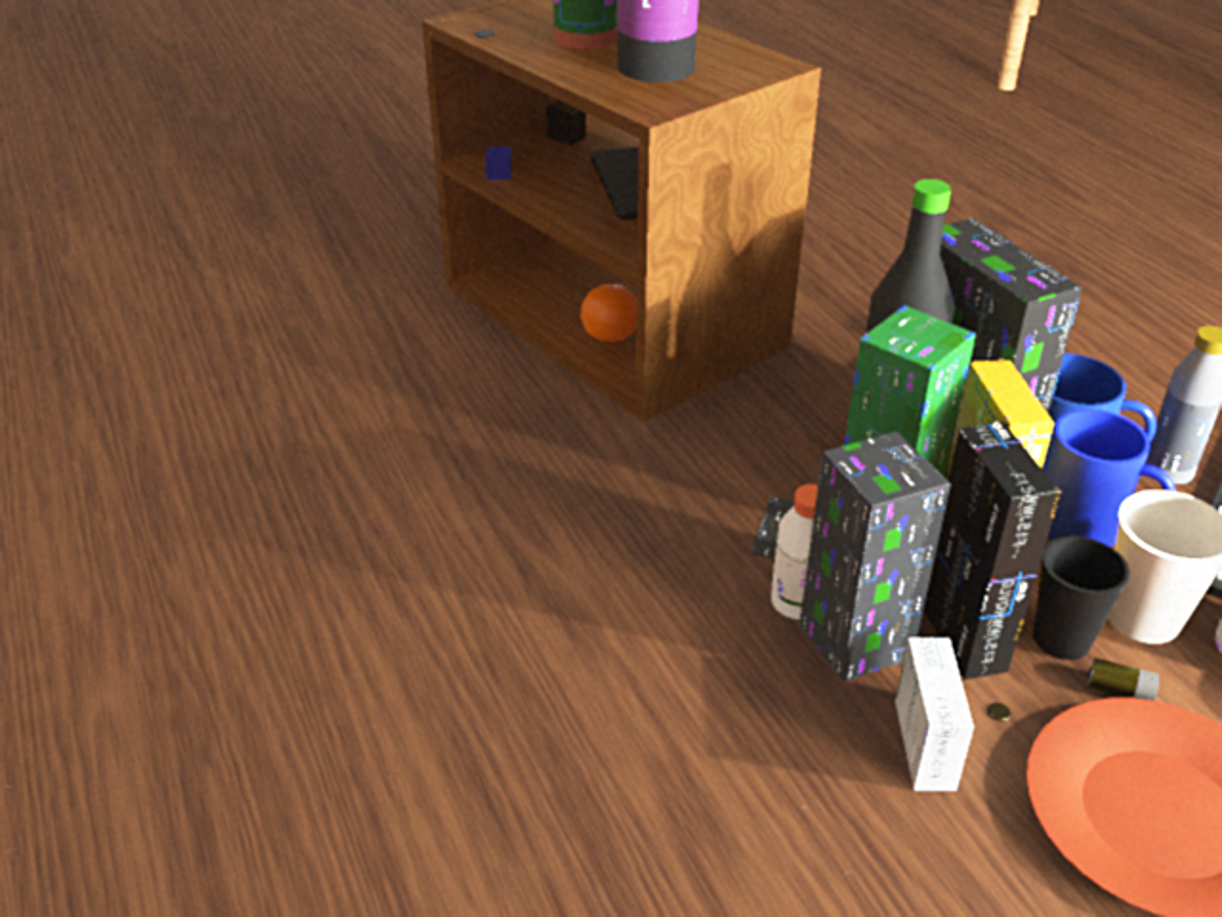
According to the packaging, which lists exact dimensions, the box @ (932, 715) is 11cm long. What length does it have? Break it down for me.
Physical size ≈ 11.0 cm (given)
So the length is 11.0 cm.
